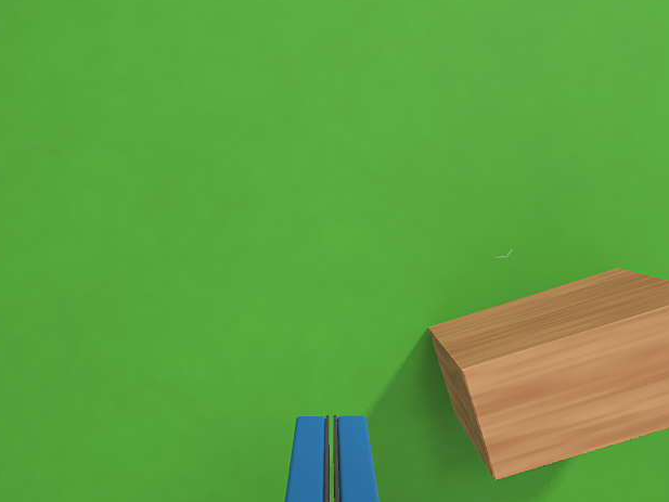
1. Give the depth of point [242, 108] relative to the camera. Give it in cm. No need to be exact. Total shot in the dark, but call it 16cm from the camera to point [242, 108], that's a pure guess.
20
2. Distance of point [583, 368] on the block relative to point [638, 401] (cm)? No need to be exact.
2
